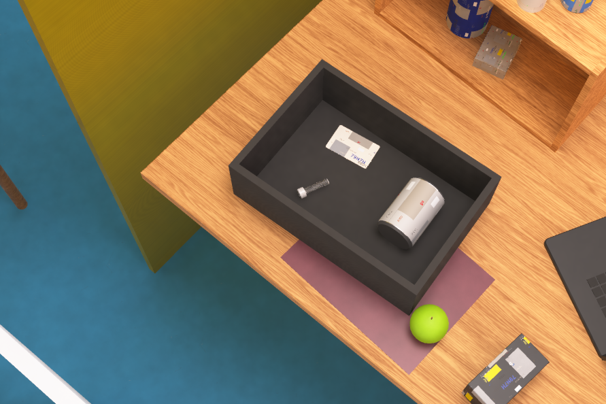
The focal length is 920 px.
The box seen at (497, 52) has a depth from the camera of 177 centimetres.
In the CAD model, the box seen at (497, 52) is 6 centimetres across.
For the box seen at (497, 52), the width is 6 centimetres.
